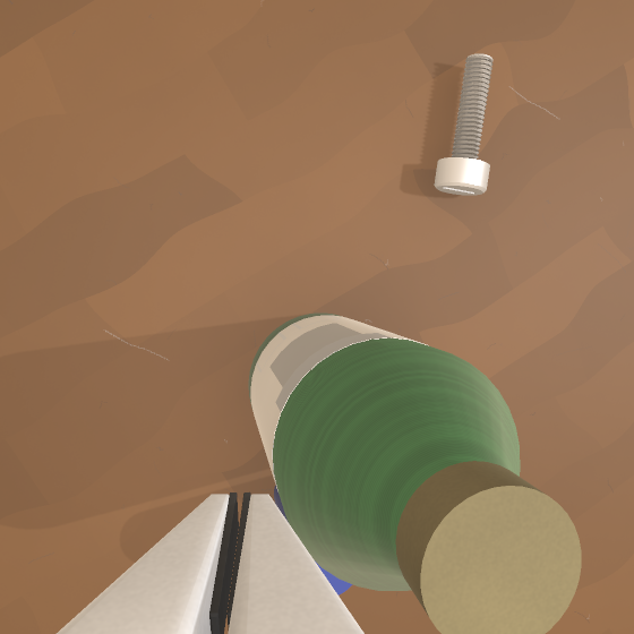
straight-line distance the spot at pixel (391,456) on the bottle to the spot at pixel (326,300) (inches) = 5.7
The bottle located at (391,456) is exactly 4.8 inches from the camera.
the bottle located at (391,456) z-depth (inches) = 4.8
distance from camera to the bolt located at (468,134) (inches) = 10
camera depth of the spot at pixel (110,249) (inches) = 9.6
